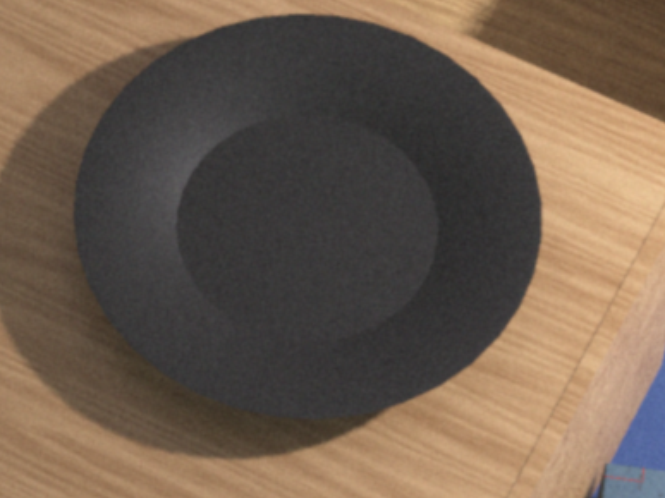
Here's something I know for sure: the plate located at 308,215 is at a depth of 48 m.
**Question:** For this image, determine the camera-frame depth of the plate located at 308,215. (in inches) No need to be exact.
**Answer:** Roughly 48 inches. The 48 m figure must have the wrong number or unit.

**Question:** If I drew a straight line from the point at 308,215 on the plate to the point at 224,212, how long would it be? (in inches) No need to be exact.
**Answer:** 1 inch

